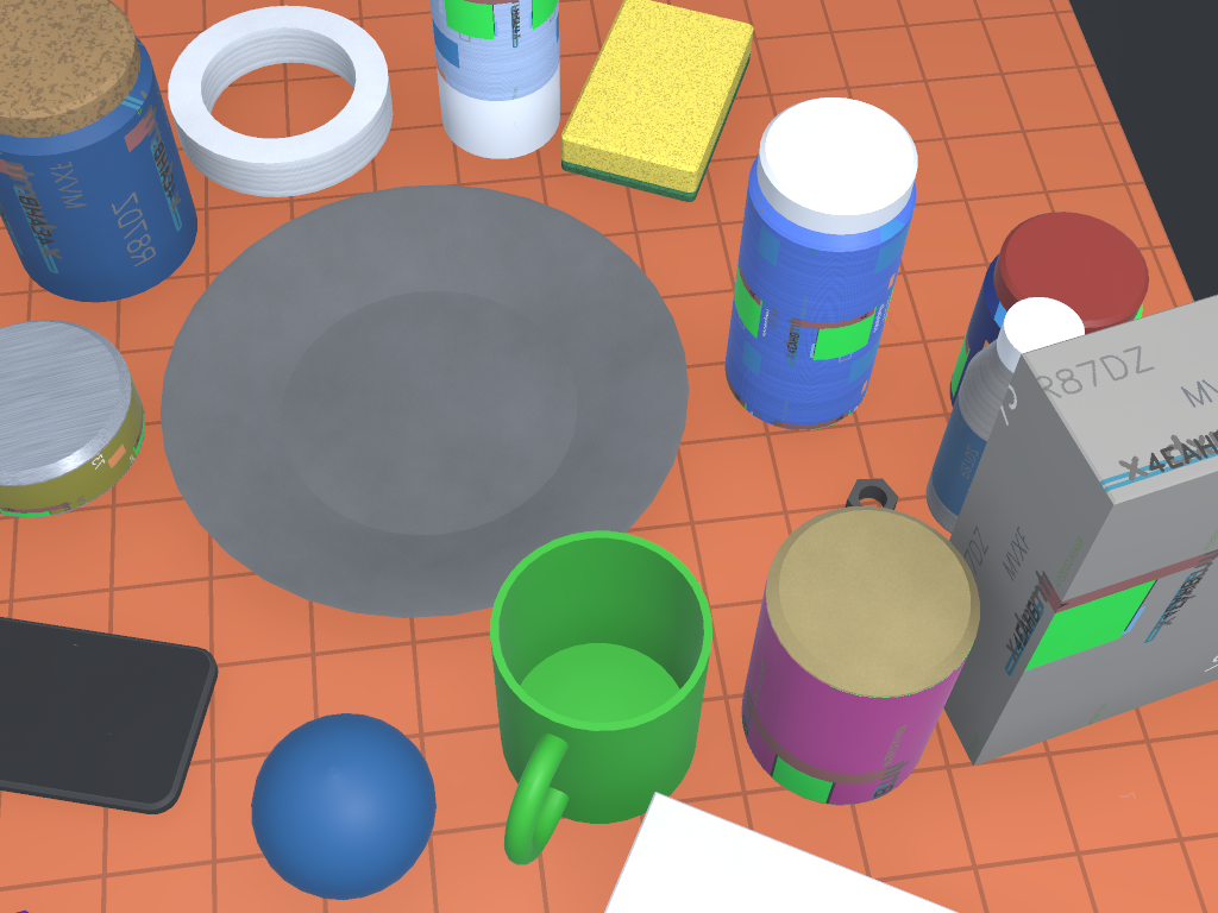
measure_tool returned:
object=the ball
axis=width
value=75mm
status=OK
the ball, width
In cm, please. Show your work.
Real span ≈ 7.5 cm, as given
So the width is 7.5 cm.
